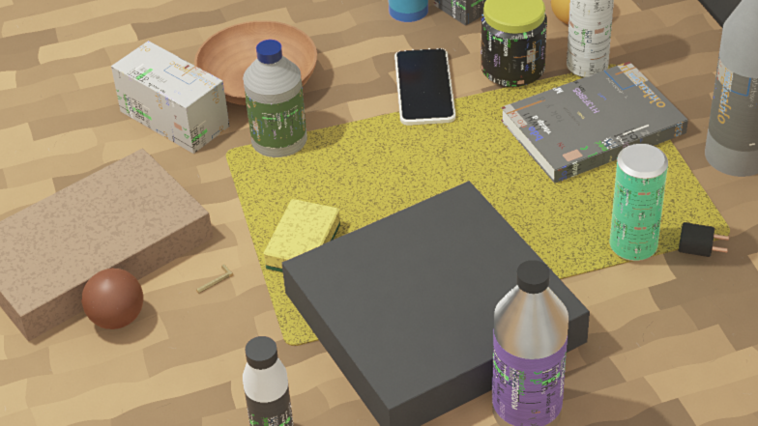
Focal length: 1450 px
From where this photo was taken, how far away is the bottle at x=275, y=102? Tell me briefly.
The bottle at x=275, y=102 is at a depth of 1.69 meters.
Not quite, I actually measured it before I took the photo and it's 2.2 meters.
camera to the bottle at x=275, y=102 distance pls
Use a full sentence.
In camera coordinates, the bottle at x=275, y=102 has a depth of 2.2 meters.
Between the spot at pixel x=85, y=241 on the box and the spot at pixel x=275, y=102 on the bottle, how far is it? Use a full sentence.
The vector from the spot at pixel x=275, y=102 on the bottle to the spot at pixel x=85, y=241 on the box has a length of 0.35 meters.
